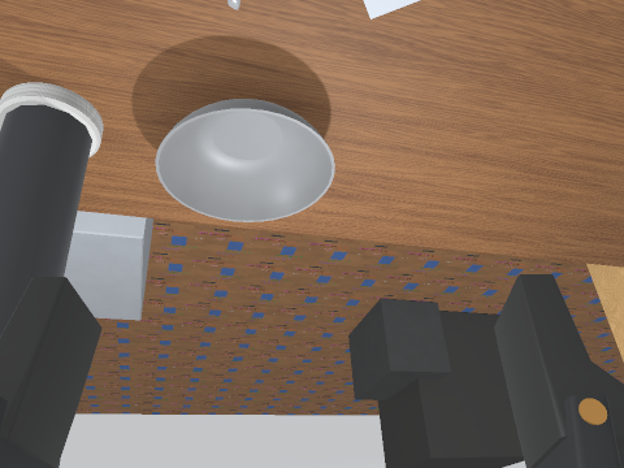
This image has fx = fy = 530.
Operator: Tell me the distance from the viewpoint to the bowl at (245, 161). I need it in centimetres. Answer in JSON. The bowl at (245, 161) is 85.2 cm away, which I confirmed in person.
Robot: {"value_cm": 85.2}
